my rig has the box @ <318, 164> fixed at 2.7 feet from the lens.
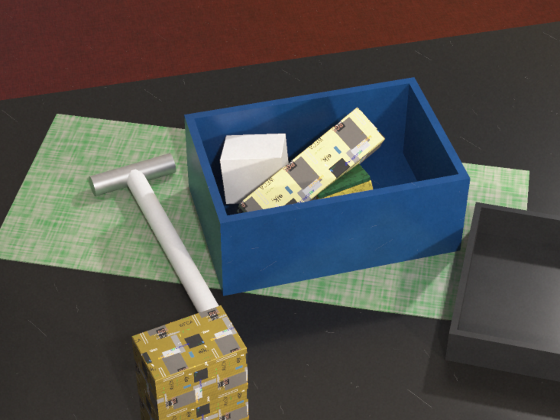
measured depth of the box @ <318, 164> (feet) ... 2.7
